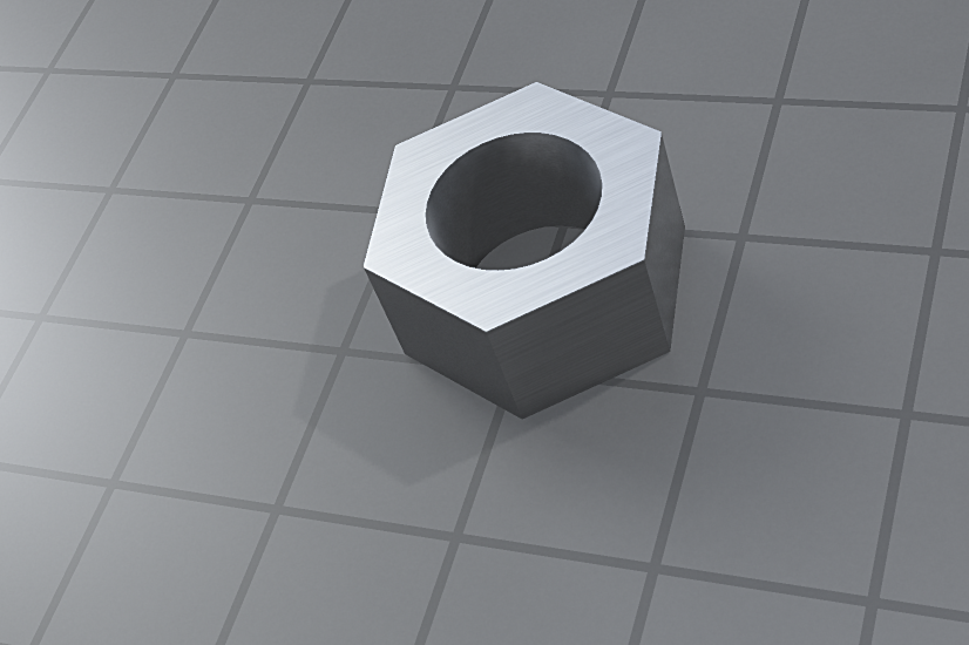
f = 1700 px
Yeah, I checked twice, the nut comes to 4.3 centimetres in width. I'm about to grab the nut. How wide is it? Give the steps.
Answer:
Actual size = 4.3 cm, as given
There's nothing to calculate: the width is 4.3 cm.
